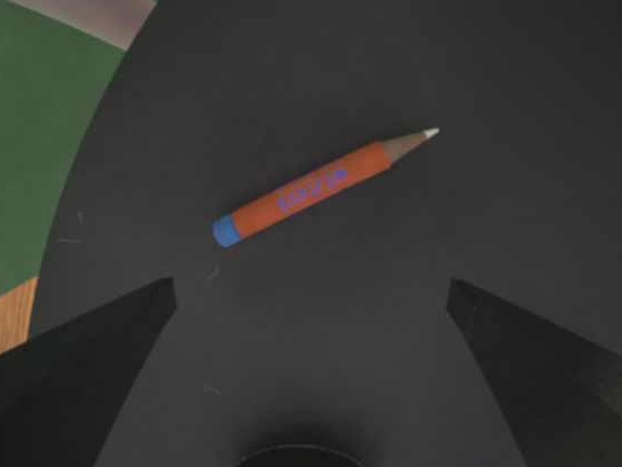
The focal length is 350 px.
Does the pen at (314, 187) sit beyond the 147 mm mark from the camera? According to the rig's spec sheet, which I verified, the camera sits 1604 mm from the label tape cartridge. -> nope
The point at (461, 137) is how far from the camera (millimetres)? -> approx. 131 mm
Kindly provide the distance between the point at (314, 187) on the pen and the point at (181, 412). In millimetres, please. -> approx. 141 mm
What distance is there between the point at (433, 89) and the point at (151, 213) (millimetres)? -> approx. 128 mm
